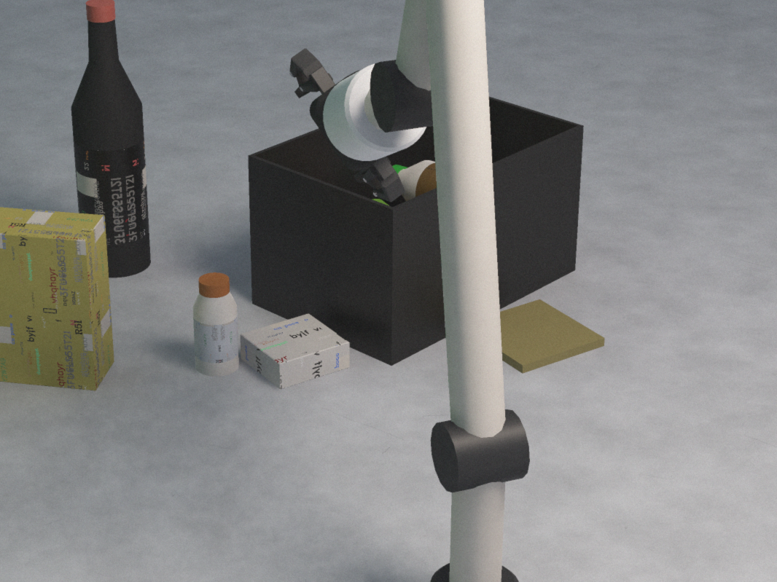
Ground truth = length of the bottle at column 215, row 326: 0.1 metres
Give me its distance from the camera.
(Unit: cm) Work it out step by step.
Actual span = 10.0 cm (your figure)
Edges: (213, 272), (217, 376)
Apparent span = √((217 - 213)² + (376 - 272)²) = 104 px
Focal length ≈ 1860 px
Distance from the camera = focal length · actual span / apparent span = 1860 · 10.0 / 104 = 178.8 cm
